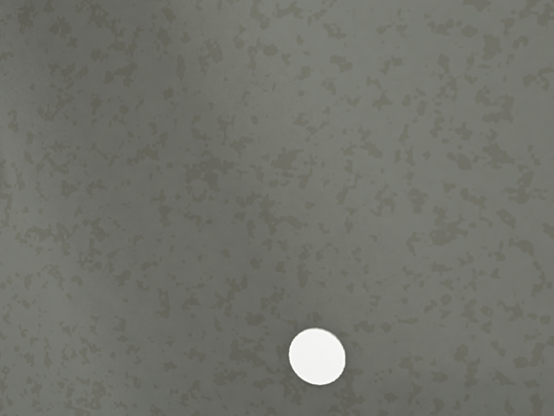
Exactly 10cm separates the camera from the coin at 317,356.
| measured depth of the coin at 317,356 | 10cm |
